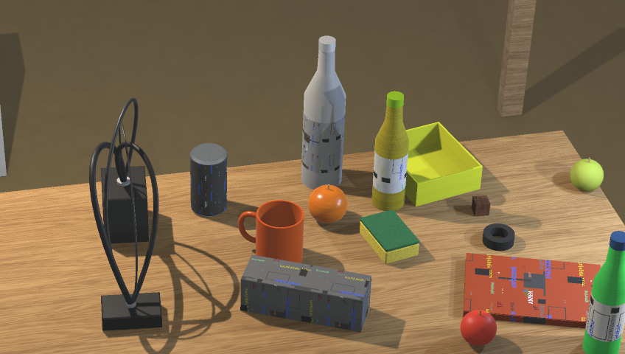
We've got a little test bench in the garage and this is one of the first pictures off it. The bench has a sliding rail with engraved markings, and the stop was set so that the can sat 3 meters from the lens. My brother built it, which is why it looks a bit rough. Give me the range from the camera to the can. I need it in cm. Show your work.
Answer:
Distance = 300.0 cm (from the question)
There's nothing to calculate: the depth is 300.0 cm.
